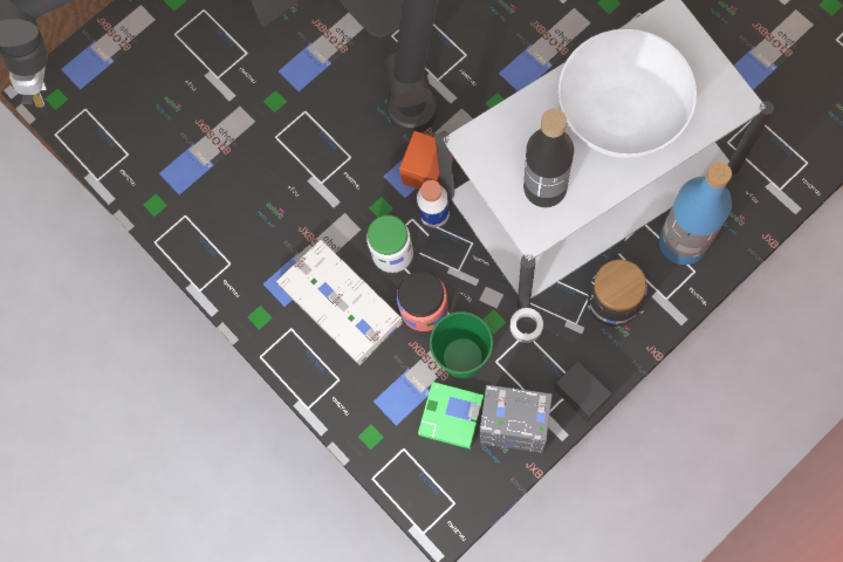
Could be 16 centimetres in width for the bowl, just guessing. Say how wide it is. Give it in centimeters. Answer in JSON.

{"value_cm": 18}

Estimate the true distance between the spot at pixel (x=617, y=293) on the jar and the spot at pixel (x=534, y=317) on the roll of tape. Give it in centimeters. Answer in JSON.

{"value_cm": 15}

